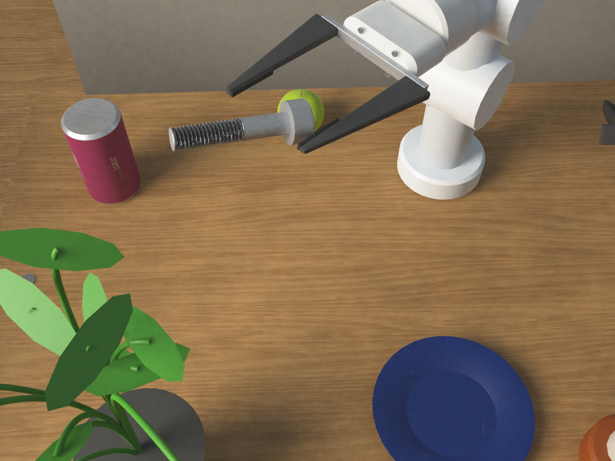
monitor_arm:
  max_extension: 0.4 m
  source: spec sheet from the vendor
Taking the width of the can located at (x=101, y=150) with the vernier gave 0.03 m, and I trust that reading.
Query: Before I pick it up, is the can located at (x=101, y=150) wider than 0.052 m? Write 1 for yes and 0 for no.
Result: 0
